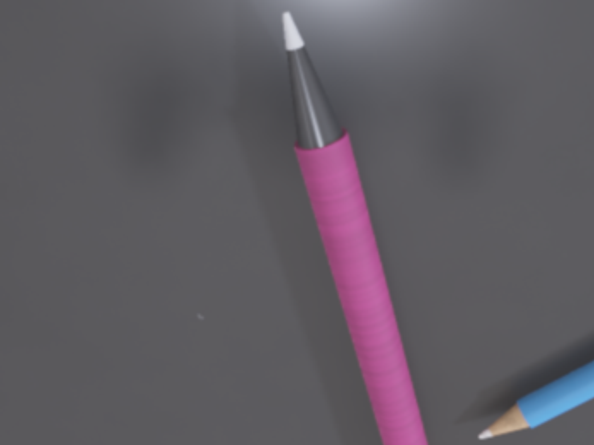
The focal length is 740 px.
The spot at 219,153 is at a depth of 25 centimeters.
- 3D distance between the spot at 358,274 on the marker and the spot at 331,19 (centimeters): 8
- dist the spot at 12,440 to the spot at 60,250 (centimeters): 10
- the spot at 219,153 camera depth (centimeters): 25
